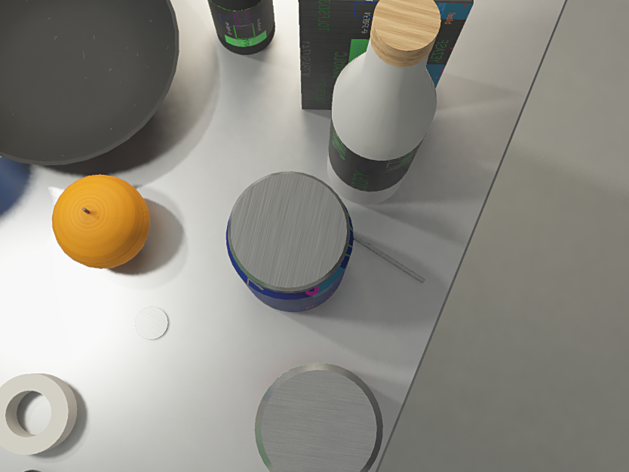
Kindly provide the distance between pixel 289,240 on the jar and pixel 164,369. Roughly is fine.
around 17 centimetres
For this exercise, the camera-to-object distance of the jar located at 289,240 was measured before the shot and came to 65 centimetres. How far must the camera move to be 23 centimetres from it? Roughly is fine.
42 centimetres
